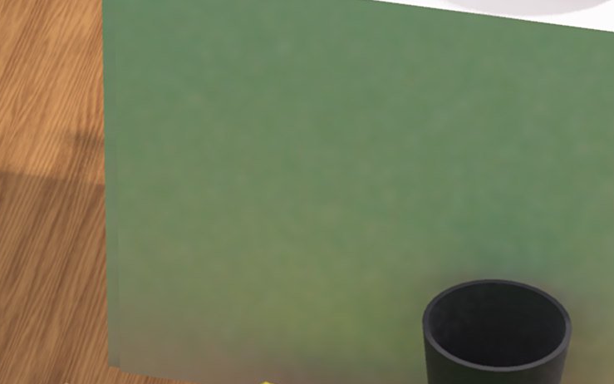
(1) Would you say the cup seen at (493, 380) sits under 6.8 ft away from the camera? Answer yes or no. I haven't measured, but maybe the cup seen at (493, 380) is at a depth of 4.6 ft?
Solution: yes
